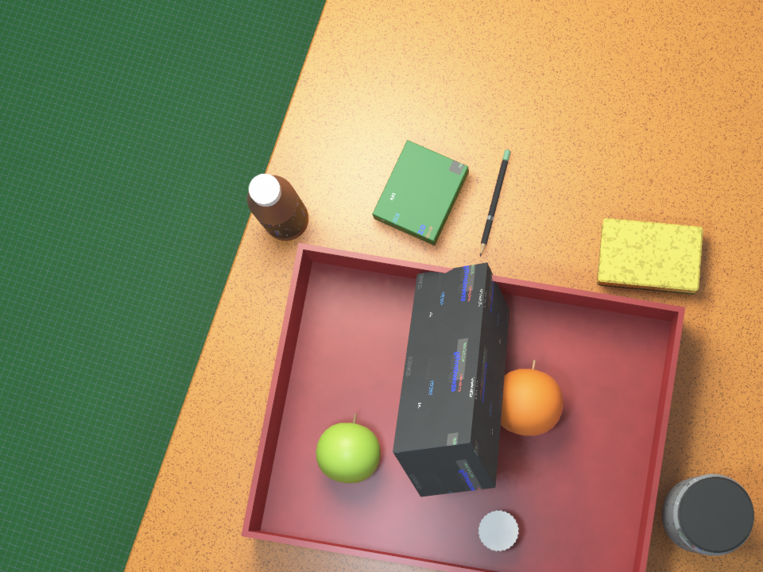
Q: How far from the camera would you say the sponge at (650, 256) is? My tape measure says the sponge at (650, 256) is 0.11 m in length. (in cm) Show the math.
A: Physical span = 11.0 cm (as stated)
Endpoints: (599, 251), (700, 260)
Apparent span = sqrt((700 - 599)^2 + (260 - 251)^2) = 101 px
Focal length: about 1440 px
Depth = focal length * physical span / apparent span = 1440 * 11.0 / 101 = 156.8 cm
